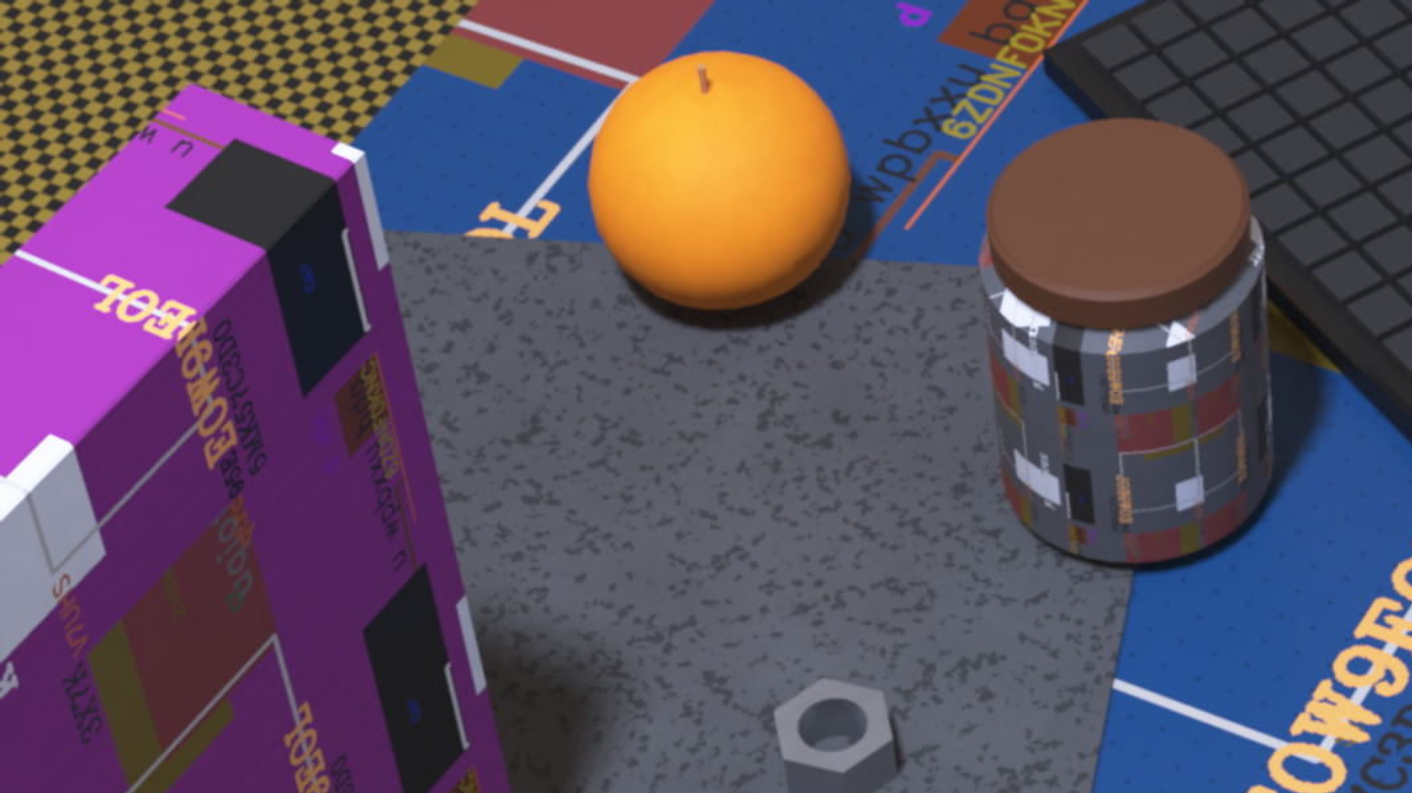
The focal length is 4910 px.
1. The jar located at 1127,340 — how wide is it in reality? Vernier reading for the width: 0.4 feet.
0.4 feet
